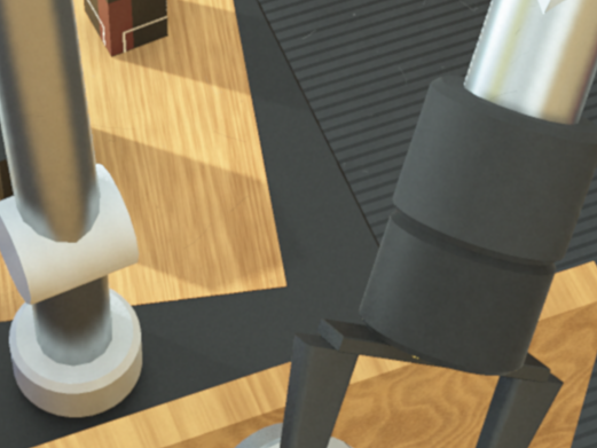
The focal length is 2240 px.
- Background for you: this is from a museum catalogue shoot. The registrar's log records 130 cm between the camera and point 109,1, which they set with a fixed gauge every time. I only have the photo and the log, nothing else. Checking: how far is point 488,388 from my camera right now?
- Depth: 100.3 cm.
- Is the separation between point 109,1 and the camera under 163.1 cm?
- yes
